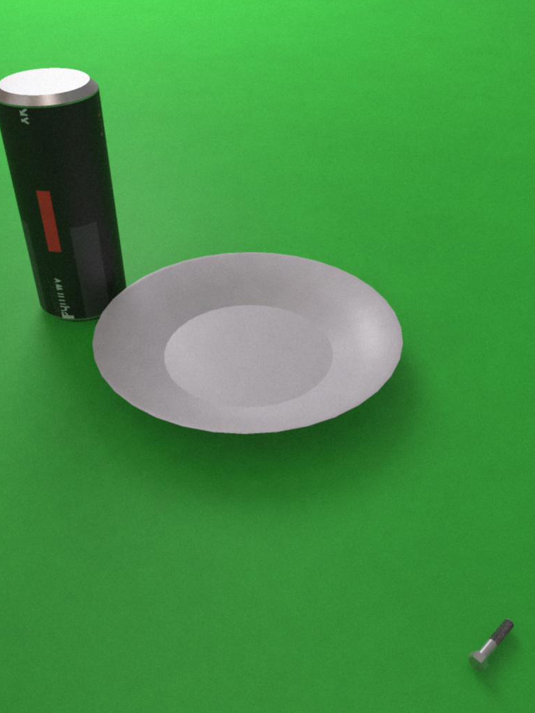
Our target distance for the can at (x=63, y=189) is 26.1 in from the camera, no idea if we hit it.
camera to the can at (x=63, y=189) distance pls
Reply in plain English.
About 14.7 in from the camera.
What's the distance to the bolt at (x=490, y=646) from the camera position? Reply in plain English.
That's 10.2 in.
